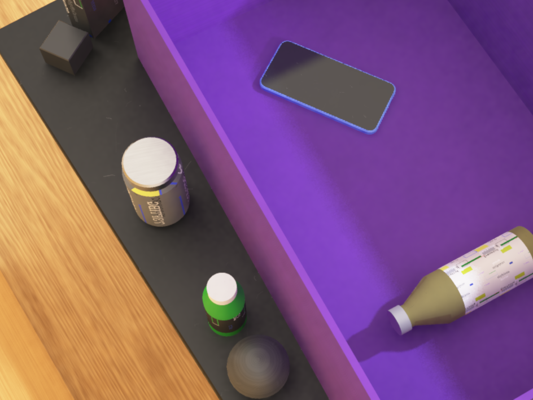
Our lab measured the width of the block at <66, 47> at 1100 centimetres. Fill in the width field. It looks closer to 5.2 centimetres, so I'd double-check that 1100 centimetres.
